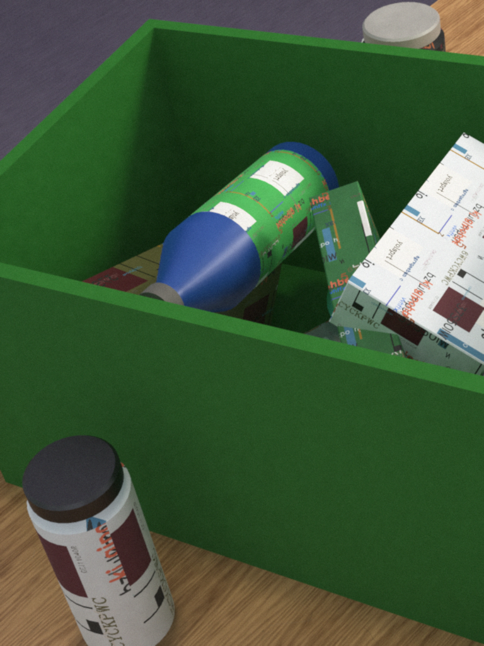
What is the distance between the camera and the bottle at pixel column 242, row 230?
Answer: ~824 mm
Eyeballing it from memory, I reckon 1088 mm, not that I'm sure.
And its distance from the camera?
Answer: ~824 mm
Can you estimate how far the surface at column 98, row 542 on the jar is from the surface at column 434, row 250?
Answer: ~264 mm
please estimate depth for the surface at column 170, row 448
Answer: ~785 mm
